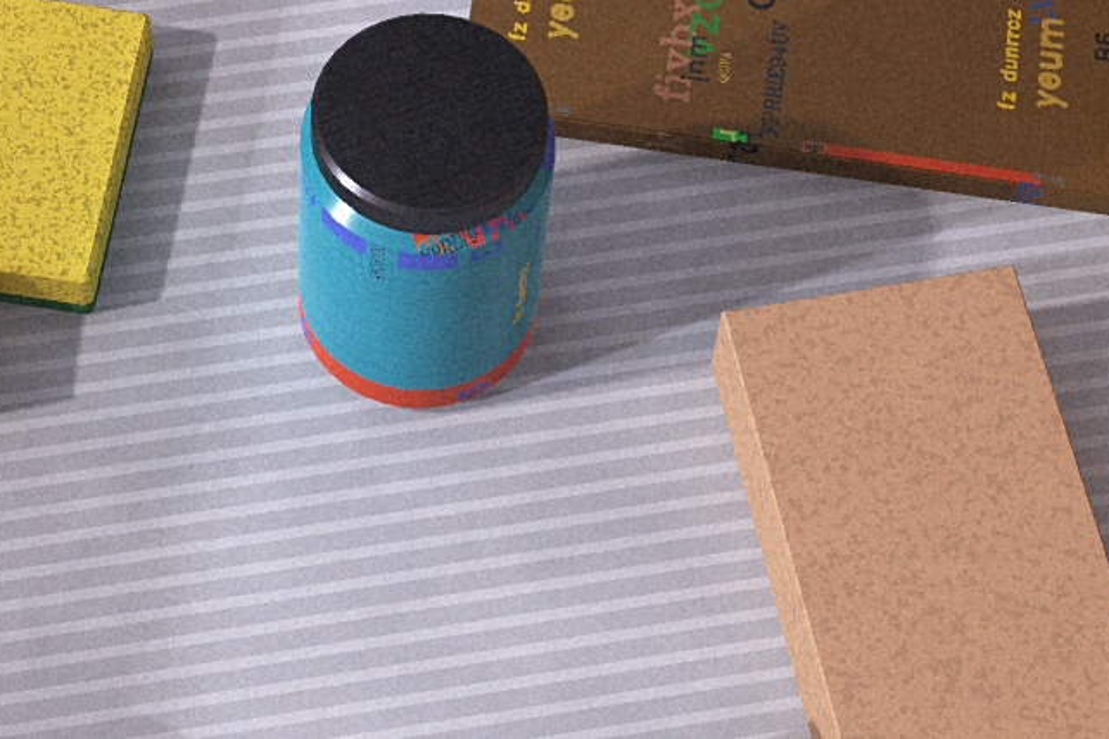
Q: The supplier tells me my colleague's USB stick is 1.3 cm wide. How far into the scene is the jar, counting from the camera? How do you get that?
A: True size ≈ 8.0 cm
Edge pixels: (299, 205), (546, 216)
Apparent size = √((546 - 299)² + (216 - 205)²) = 247 px
Focal length ≈ 3720 px
Distance from the camera = focal length · true size / apparent size = 3720 · 8.0 / 247 = 120.5 cm
